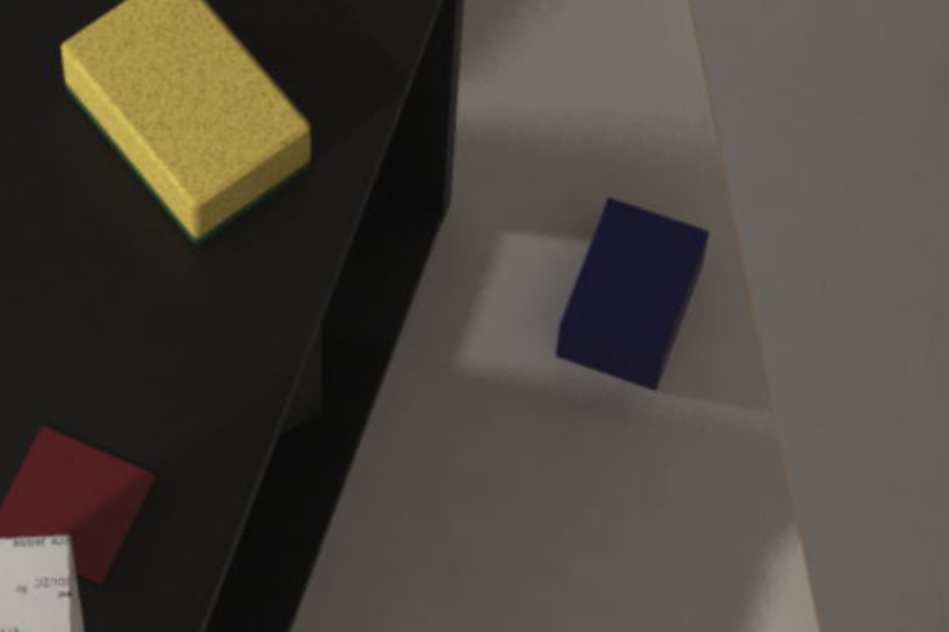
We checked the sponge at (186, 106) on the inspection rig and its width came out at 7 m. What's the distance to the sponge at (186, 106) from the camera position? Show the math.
7 m can't be right, so I'll go by the picture.
Actual size ≈ 6.5 cm
Edge pixels: (124, 156), (249, 53)
Apparent size = √((249 − 124)² + (156 − 53)²) = 162 px
Focal length ≈ 4430 px
Depth = focal length × actual size ÷ apparent size = 4430 × 6.5 ÷ 162 = 177.7 cm
